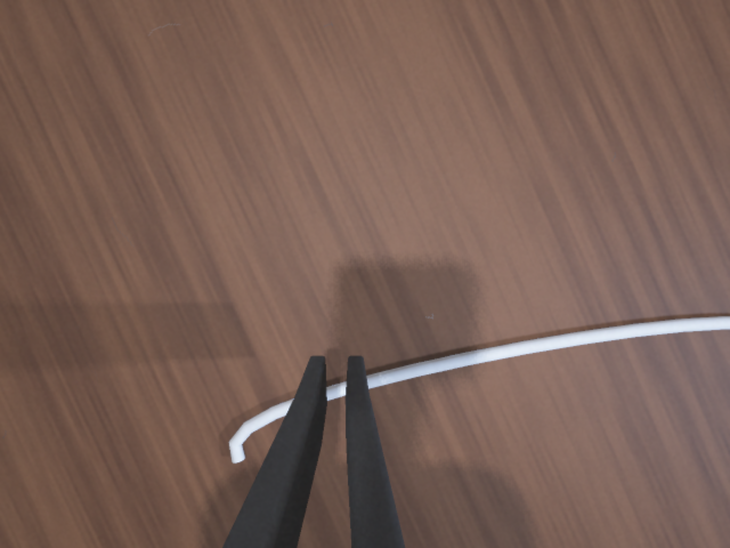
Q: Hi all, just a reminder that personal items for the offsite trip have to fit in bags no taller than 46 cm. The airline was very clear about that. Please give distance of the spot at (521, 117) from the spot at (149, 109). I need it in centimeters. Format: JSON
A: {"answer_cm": 16.9}
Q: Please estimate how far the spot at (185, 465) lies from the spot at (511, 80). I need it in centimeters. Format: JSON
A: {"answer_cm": 23.1}
